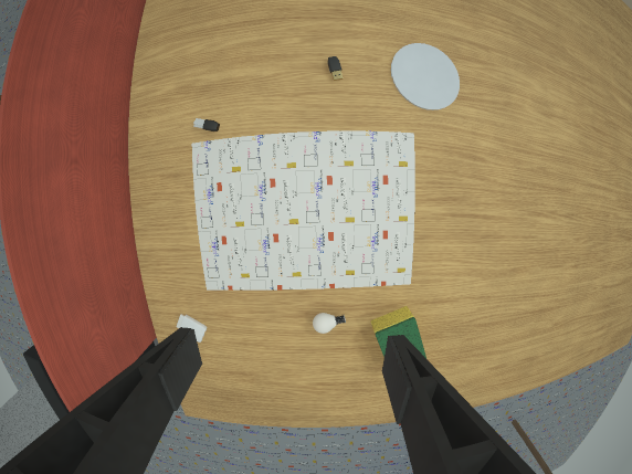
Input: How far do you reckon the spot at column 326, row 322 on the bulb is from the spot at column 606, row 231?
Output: 0.63m
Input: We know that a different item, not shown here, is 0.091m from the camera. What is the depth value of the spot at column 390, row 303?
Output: 0.378m from the camera.
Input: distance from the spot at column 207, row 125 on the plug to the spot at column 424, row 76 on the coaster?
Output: I'd say 0.296m.
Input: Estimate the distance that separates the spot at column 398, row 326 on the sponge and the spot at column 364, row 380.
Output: Estimated: 0.142m.
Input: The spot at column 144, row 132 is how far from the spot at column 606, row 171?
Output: About 0.853m.
